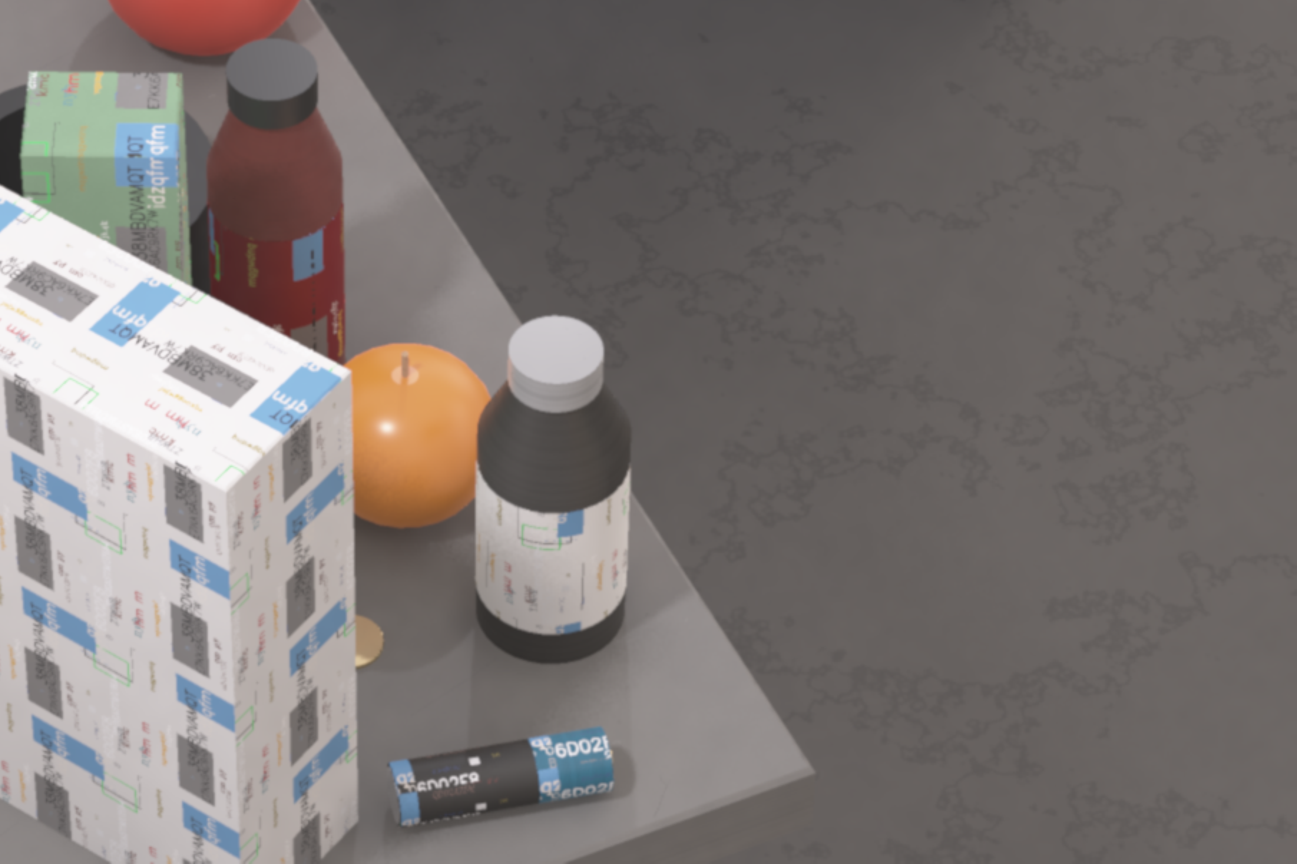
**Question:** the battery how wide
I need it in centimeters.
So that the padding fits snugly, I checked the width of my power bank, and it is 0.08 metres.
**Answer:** Looks like 2 centimeters.

